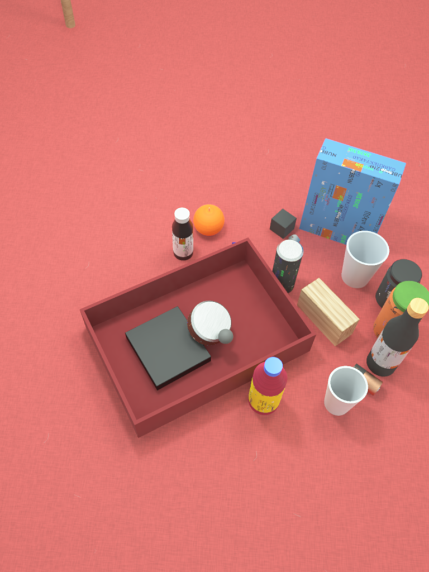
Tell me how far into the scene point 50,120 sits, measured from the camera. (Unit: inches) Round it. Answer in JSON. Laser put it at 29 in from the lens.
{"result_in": 29}
